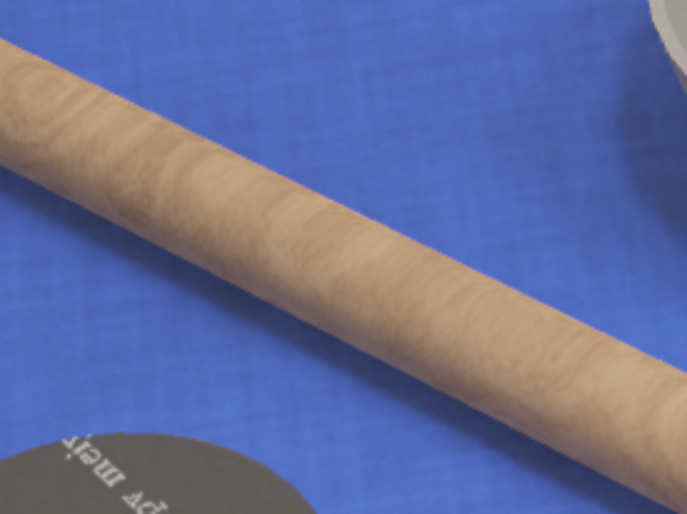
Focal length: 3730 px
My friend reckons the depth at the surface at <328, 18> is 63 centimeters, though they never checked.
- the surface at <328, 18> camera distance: 84.2 centimeters.
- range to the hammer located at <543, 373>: 71.6 centimeters.
